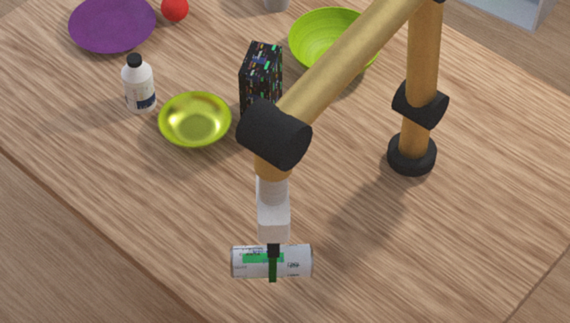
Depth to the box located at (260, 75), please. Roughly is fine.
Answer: 1.8 metres
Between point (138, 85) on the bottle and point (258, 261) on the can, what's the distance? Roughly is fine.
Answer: 0.5 metres
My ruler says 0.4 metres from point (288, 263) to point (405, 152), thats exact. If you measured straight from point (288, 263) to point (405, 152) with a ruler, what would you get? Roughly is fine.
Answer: 0.4 metres
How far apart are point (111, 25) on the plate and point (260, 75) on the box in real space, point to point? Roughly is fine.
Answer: 0.5 metres
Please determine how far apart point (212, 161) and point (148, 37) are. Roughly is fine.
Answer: 0.3 metres
